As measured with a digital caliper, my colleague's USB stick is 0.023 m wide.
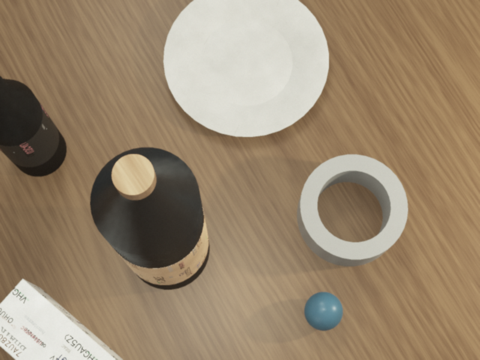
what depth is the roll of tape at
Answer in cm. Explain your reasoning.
Real span ≈ 11.7 cm
Edge pixels: (311, 249), (390, 170)
Span in pixels = √((390 − 311)² + (249 − 170)²) = 112 px
Focal length ≈ 810 px
Depth = focal length × real span / span in pixels = 810 × 11.7 / 112 = 84.6 cm
